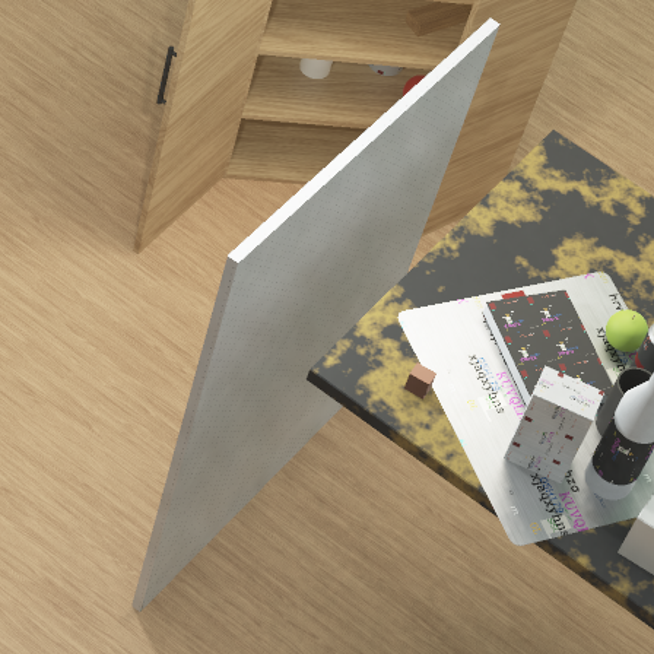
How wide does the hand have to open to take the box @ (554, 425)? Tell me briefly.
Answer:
0.1m wide.
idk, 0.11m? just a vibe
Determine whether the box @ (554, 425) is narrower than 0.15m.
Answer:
Yep.
